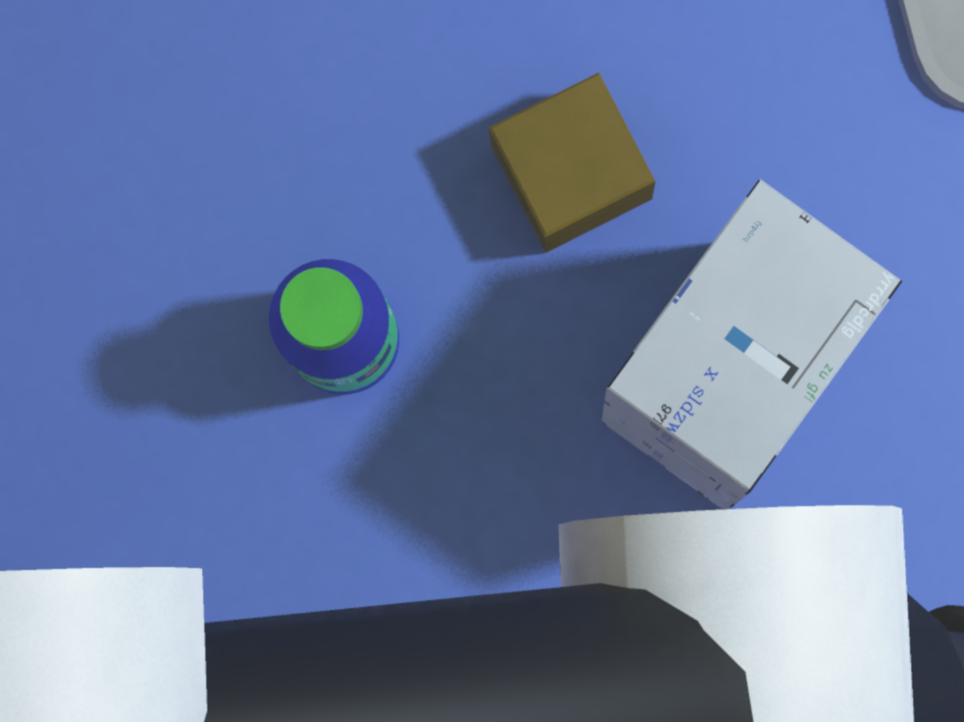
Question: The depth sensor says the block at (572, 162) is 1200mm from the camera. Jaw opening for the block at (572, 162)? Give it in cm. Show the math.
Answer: Distance = 120.0 cm (as stated)
Endpoints: (515, 191), (629, 133)
Size in pixels = √((629 − 515)² + (191 − 133)²) = 128 px
Focal length ≈ 2880 px
Physical size = distance × size in pixels / focal length = 120.0 × 128 / 2880 = 5.3 cm
